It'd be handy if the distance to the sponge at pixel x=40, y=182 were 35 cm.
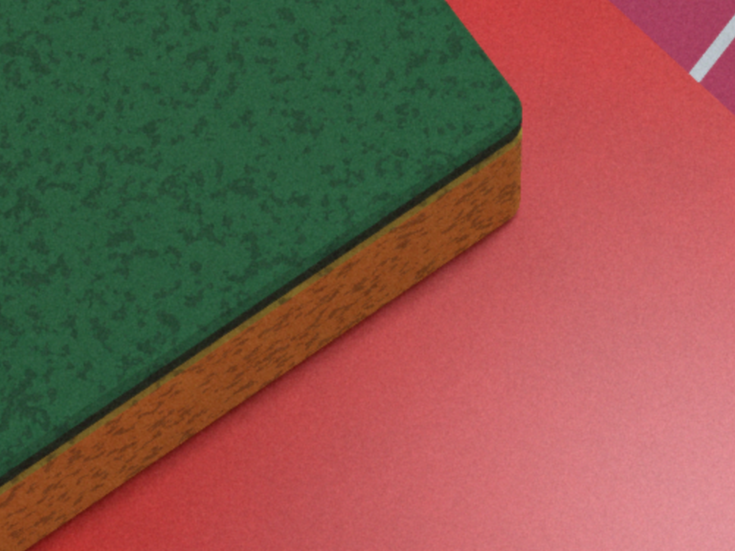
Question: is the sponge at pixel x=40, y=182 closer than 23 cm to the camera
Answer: No.

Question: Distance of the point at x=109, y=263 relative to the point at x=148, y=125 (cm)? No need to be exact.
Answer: 2

